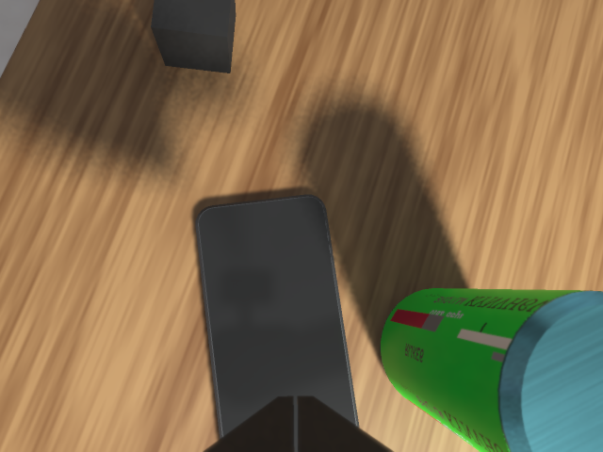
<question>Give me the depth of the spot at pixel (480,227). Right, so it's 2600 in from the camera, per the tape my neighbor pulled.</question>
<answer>I think there's been a mix-up: it looks like 10 in, not 2600 in.</answer>
